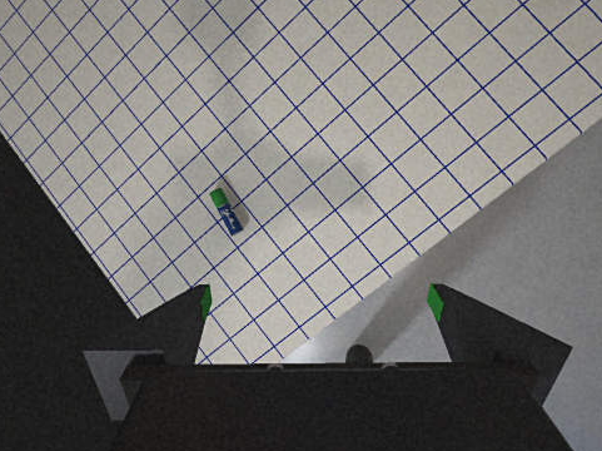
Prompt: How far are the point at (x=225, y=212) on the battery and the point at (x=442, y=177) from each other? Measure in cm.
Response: 21.5 centimeters

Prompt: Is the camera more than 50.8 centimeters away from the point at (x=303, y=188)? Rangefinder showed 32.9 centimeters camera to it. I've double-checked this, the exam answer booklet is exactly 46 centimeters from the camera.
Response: no

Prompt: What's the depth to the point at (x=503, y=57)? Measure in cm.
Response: 29.1 centimeters

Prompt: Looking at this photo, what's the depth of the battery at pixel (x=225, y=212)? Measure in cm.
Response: 33 centimeters

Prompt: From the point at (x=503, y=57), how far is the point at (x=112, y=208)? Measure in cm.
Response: 42.9 centimeters

